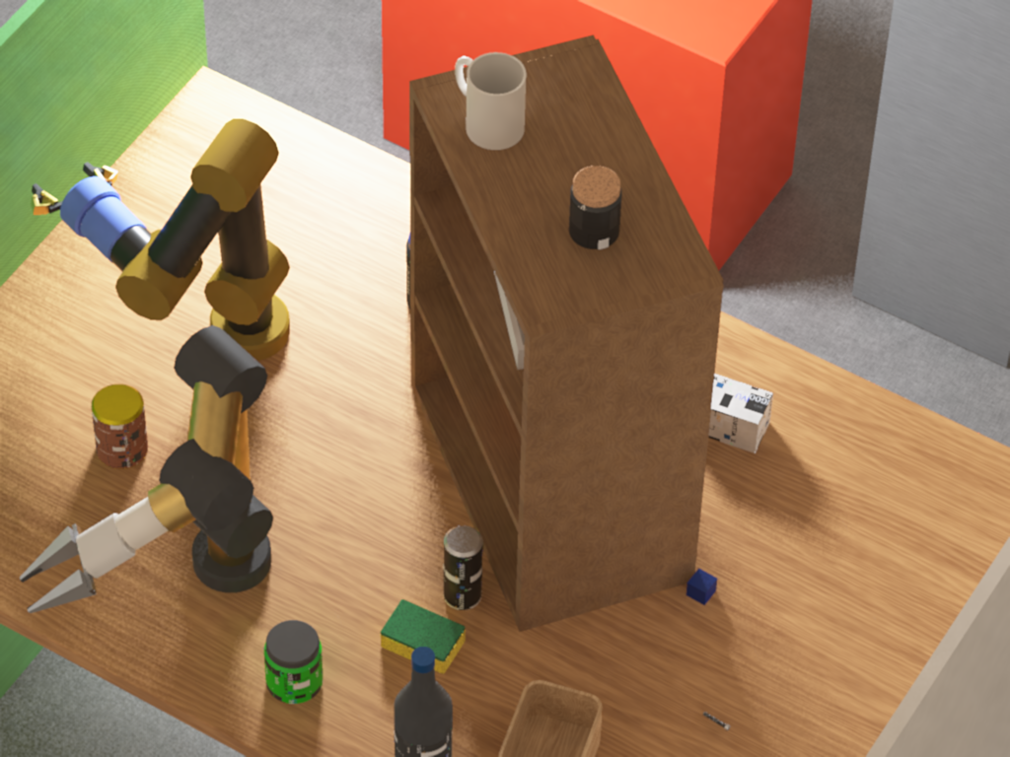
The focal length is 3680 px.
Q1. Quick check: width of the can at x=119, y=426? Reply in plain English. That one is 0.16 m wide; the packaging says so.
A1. 0.16 m wide.

